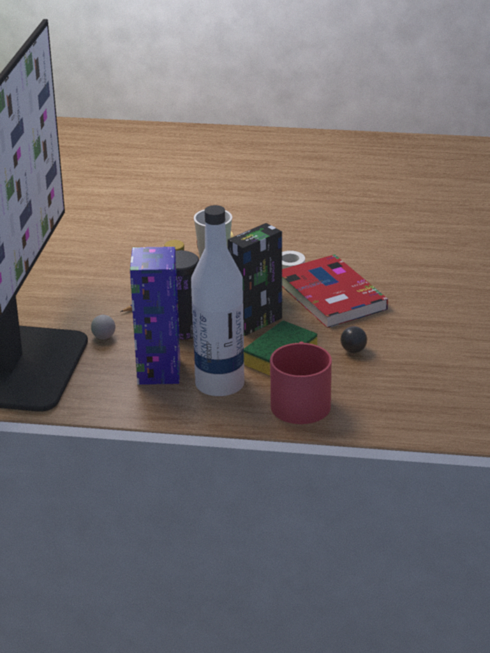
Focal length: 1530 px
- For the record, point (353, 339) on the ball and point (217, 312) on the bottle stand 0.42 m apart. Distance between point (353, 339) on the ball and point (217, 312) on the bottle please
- 0.42 m
